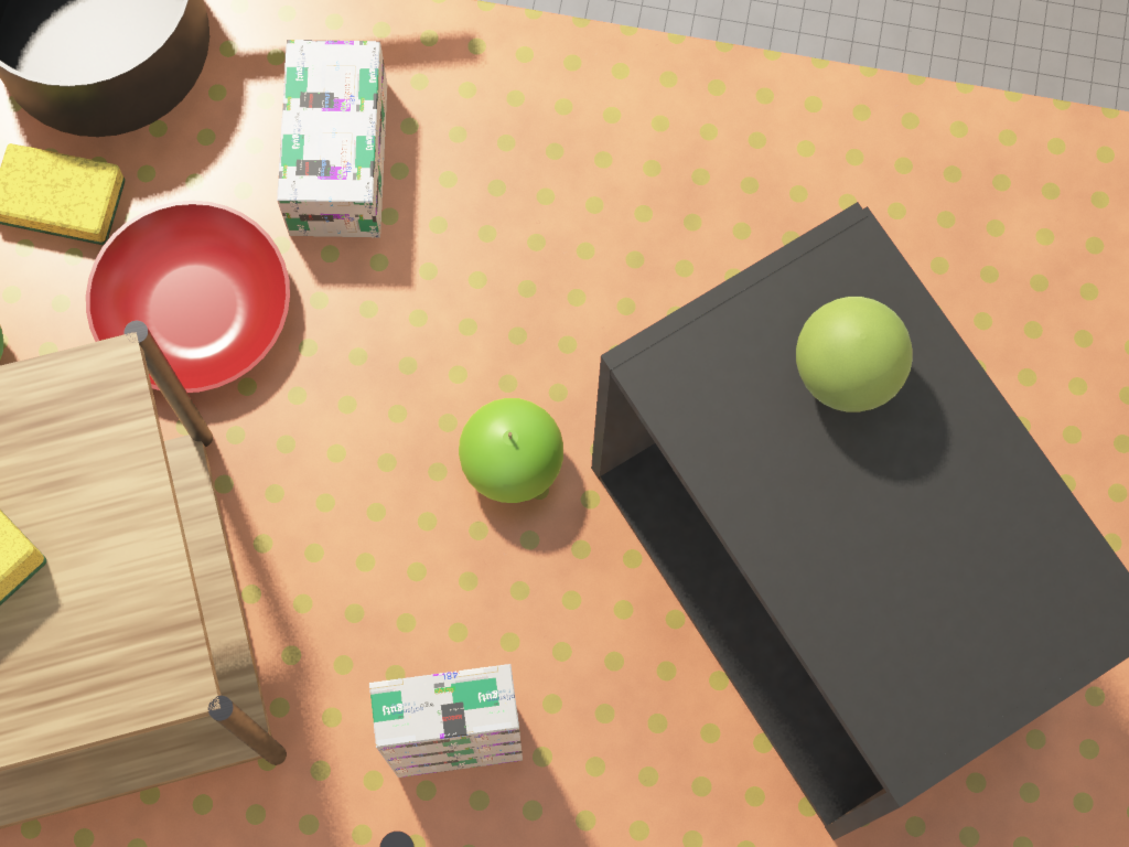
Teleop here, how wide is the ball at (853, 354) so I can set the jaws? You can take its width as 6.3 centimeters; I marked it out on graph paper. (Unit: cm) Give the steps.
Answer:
Physical size ≈ 6.3 cm (as stated)
There's nothing to calculate: the width is 6.3 cm.
